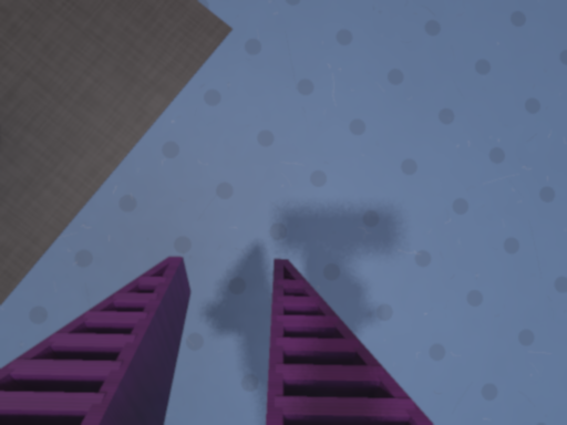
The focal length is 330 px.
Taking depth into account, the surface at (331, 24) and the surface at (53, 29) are 17.9 cm apart.
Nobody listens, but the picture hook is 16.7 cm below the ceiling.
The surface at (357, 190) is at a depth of 21.6 cm.
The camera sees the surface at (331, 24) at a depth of 22 cm.
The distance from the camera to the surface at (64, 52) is 21 cm.
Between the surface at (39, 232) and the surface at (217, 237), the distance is 11 cm.
